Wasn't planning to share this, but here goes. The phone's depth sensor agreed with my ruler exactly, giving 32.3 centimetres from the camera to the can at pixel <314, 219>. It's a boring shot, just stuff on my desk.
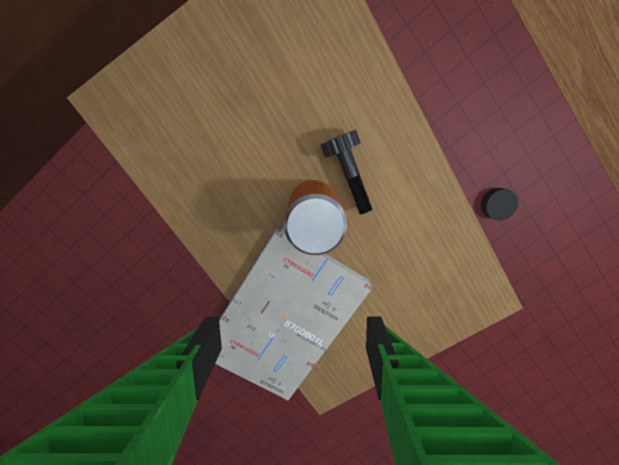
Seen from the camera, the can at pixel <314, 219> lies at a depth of 32.3 centimetres.
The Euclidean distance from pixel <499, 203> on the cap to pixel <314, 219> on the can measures 26.6 centimetres.
